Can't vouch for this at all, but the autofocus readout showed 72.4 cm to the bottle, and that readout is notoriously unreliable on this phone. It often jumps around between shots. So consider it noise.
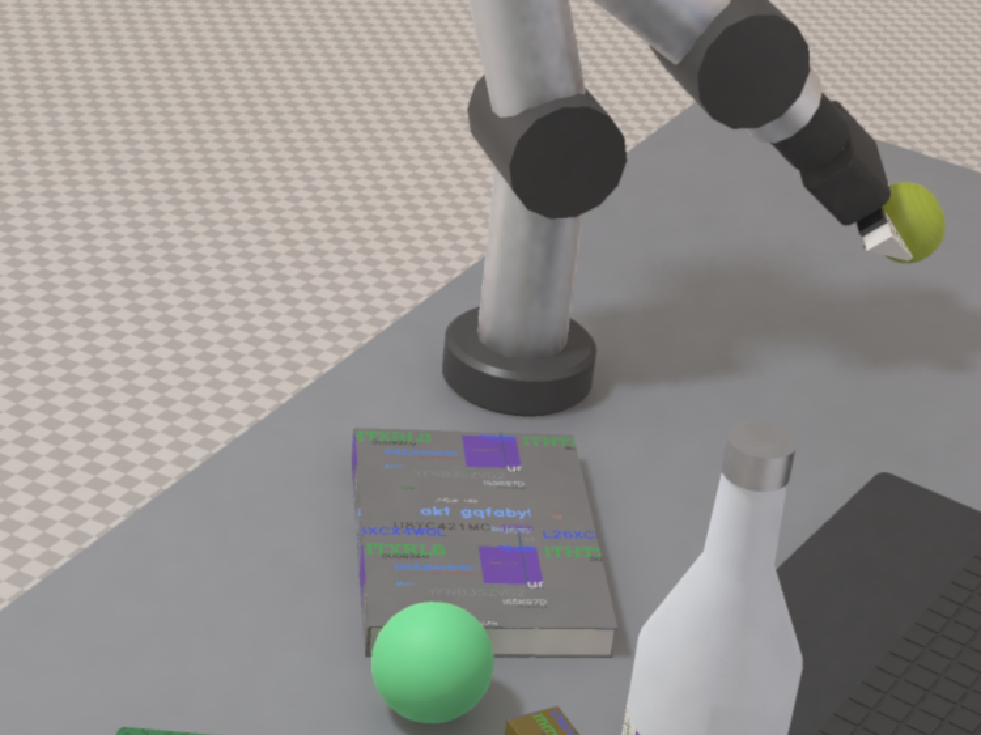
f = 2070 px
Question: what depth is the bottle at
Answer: Approx. 91.8 cm.

